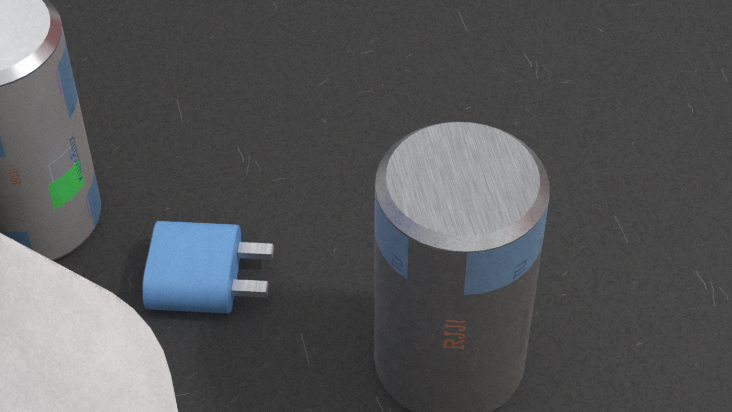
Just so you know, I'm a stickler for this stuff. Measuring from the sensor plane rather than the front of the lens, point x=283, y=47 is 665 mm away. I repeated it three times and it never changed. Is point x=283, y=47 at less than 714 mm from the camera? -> Yes
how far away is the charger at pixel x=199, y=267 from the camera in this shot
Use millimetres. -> 553 mm
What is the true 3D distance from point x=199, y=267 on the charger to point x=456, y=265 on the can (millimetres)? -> 139 mm
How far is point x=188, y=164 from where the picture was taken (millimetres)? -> 615 mm
